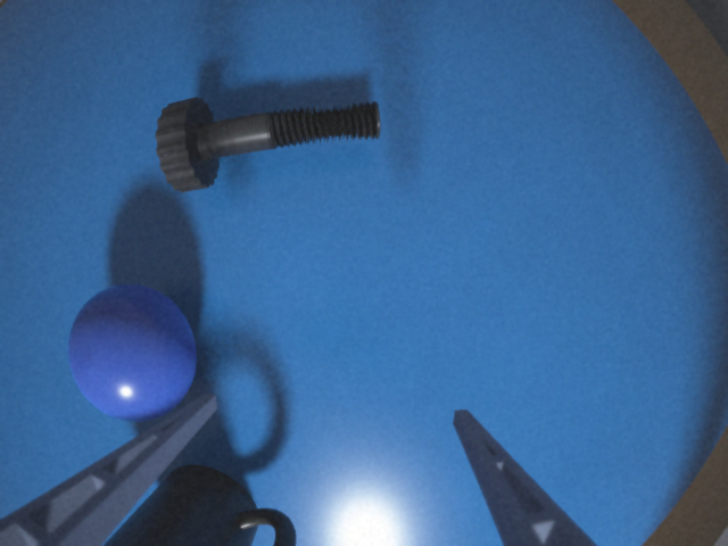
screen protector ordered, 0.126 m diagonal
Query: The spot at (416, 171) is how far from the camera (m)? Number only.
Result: 0.176
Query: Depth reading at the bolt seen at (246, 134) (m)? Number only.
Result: 0.14
